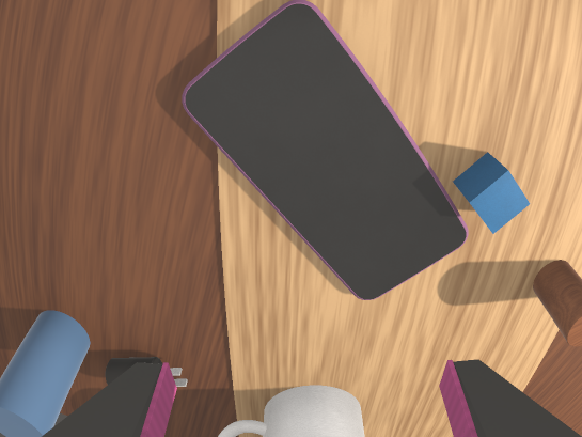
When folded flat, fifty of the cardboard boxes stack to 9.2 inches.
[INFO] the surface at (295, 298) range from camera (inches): 9.7
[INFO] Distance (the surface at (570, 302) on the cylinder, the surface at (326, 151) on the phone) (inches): 6.7
